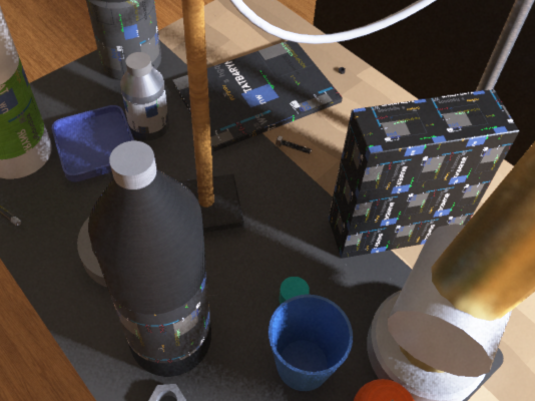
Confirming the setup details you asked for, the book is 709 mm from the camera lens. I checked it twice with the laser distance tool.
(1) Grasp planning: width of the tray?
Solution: 79 mm.
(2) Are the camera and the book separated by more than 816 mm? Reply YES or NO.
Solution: NO.
